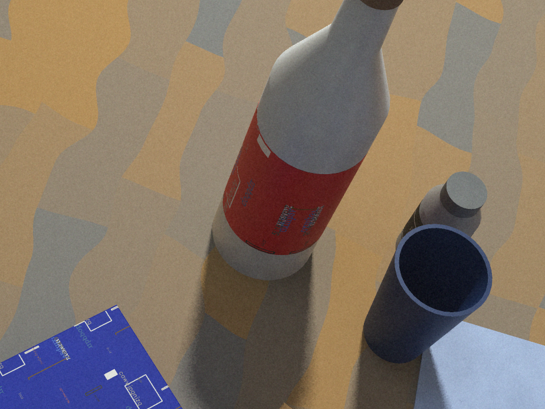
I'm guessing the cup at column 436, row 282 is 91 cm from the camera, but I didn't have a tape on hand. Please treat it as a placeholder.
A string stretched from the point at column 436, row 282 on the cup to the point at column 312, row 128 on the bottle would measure 19 cm.
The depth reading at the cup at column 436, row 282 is 86 cm.
